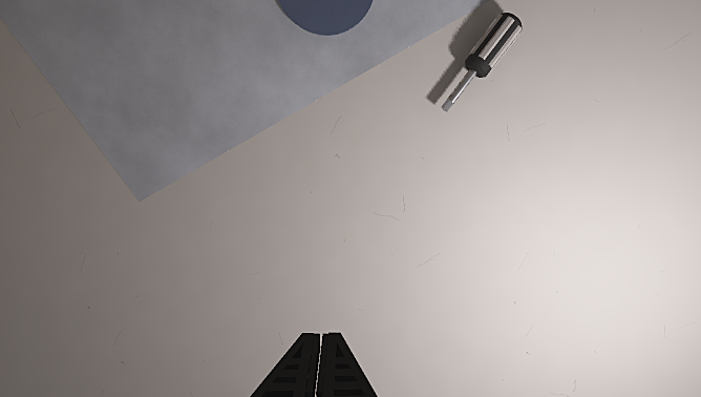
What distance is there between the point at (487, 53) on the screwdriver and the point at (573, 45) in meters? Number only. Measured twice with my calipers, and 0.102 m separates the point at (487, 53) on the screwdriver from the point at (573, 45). 0.102
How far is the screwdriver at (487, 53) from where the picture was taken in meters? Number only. 0.342
